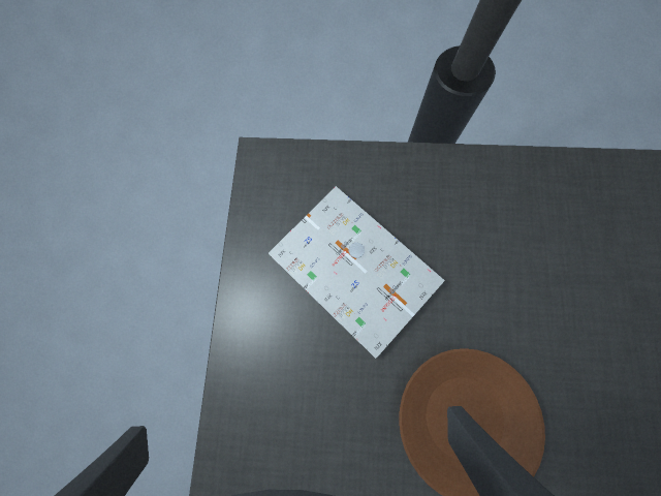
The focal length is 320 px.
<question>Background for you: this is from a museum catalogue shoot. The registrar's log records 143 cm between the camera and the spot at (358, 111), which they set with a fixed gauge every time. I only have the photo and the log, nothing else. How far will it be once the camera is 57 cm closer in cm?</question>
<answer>86</answer>
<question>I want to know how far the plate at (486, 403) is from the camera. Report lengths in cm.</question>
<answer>39</answer>
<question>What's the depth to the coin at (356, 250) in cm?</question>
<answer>42</answer>
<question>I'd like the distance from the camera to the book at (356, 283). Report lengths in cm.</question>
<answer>41</answer>
